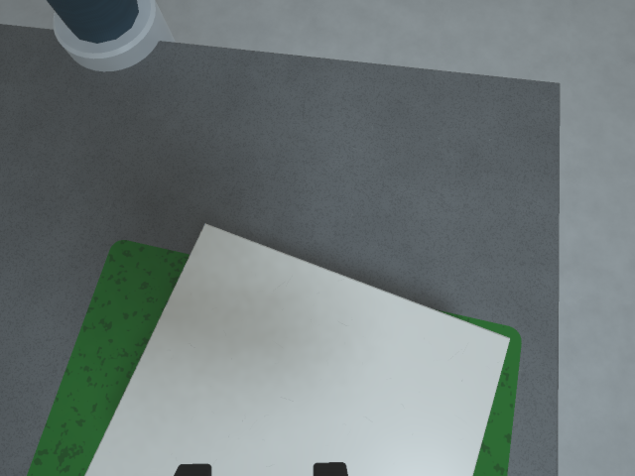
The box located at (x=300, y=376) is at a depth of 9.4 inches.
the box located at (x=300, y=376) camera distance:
9.4 inches
